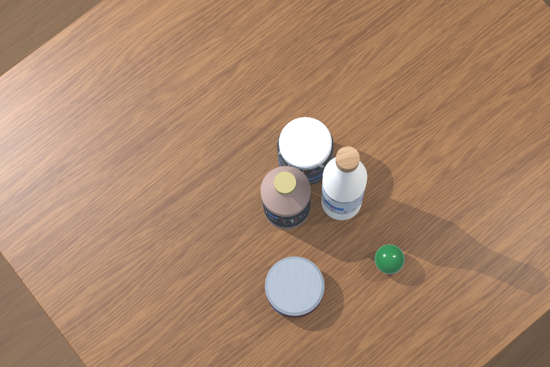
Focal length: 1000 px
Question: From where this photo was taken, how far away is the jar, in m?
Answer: approximately 1.4 m

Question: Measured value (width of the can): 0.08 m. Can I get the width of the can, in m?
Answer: 0.08 m

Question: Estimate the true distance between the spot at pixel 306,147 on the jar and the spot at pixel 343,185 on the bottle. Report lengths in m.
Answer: approximately 0.11 m

